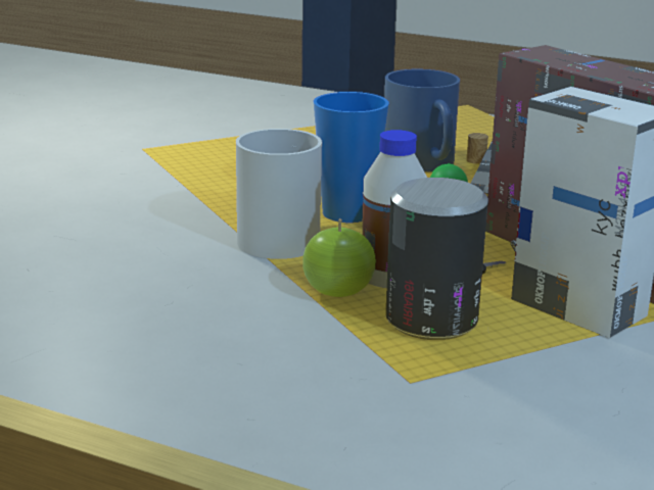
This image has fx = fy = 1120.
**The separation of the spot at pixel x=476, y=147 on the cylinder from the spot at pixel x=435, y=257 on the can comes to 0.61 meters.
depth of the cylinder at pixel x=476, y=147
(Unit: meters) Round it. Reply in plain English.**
Measured from the camera, the cylinder at pixel x=476, y=147 is 1.73 meters away.

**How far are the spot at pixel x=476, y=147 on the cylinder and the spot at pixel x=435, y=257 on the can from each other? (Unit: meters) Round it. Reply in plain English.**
From the spot at pixel x=476, y=147 on the cylinder to the spot at pixel x=435, y=257 on the can it is 0.61 meters.

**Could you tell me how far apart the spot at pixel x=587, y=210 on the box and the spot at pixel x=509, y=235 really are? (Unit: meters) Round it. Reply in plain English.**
Between the spot at pixel x=587, y=210 on the box and the spot at pixel x=509, y=235, the distance is 0.27 meters.

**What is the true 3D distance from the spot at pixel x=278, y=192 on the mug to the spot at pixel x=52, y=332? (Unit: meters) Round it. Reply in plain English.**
The 3D distance between the spot at pixel x=278, y=192 on the mug and the spot at pixel x=52, y=332 comes to 0.32 meters.

